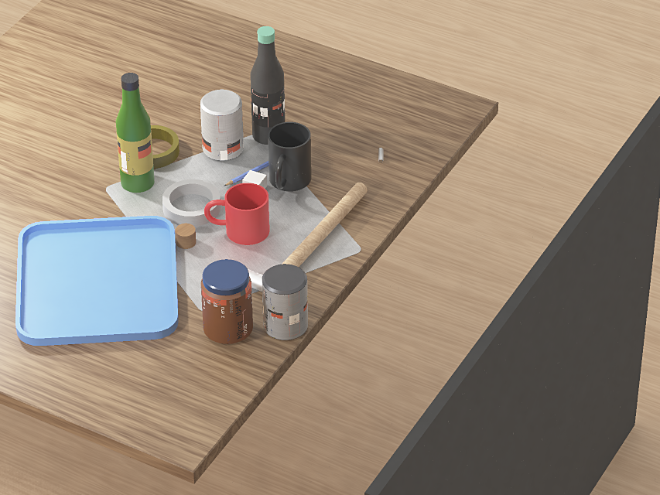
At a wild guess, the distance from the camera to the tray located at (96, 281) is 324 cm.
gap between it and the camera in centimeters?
407 cm

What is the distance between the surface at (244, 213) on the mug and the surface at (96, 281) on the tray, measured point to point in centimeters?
27 cm

